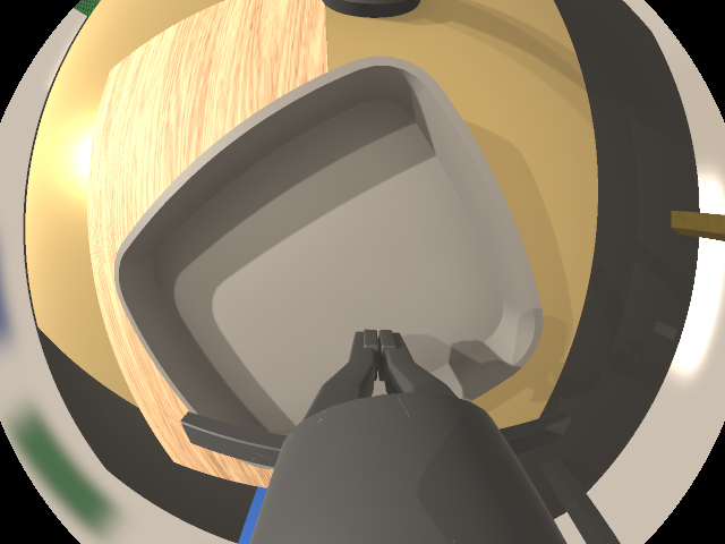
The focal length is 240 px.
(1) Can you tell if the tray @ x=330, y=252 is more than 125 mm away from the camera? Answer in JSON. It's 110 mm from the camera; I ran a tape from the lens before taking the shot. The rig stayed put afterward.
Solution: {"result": false}
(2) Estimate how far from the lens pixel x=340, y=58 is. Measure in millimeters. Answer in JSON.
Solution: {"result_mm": 94}
